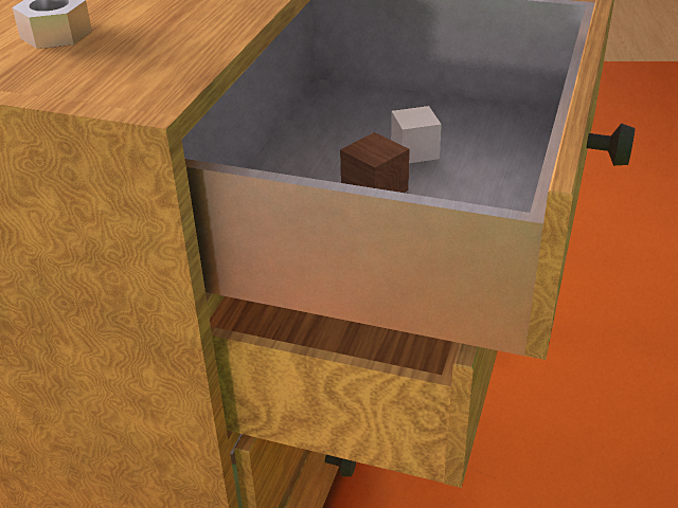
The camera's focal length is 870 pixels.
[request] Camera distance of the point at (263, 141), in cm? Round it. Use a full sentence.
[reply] The depth of the point at (263, 141) is 68 cm.
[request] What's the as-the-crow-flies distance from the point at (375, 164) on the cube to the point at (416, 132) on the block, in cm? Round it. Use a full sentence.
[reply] The direct distance between the point at (375, 164) on the cube and the point at (416, 132) on the block works out to 7 cm.
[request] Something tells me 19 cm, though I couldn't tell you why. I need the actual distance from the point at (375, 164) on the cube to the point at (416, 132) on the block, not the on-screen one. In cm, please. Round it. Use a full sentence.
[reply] The distance from the point at (375, 164) on the cube to the point at (416, 132) on the block is 7 cm.
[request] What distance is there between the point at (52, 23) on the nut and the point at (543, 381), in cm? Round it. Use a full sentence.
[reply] The distance from the point at (52, 23) on the nut to the point at (543, 381) is 71 cm.
